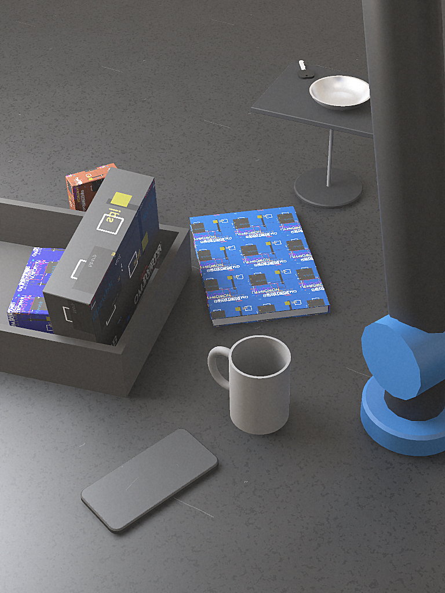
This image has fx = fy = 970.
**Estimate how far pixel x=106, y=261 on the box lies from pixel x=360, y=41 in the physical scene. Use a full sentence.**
The segment joining pixel x=106, y=261 on the box and pixel x=360, y=41 has a length of 101 centimetres.

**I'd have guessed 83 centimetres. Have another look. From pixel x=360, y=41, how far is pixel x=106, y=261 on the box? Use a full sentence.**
The Euclidean distance from pixel x=106, y=261 on the box to pixel x=360, y=41 measures 101 centimetres.

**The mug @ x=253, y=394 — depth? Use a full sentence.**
The range from the camera to the mug @ x=253, y=394 is 110.5 centimetres.

